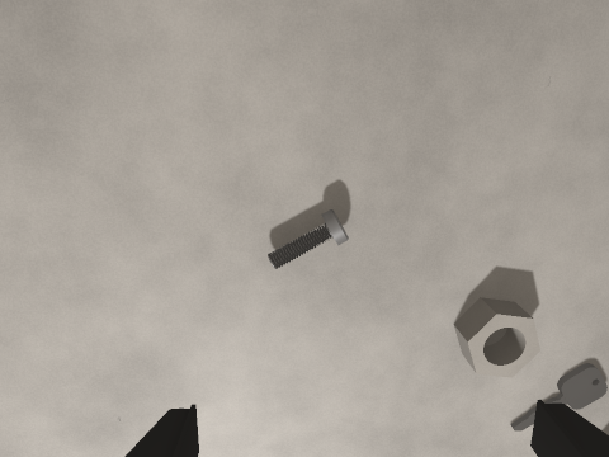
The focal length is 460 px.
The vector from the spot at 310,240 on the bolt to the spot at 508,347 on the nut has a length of 4.5 inches.
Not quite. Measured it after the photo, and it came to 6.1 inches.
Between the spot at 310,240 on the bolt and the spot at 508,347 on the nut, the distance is 6.1 inches.
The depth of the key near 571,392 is 12.8 inches.
